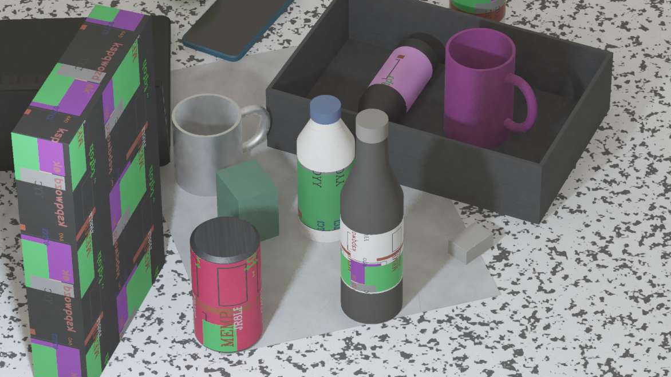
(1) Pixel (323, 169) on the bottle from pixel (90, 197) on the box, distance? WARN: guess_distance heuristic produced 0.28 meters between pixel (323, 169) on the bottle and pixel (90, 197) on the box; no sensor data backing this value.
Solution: 0.3 meters
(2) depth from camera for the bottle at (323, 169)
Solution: 3.04 meters
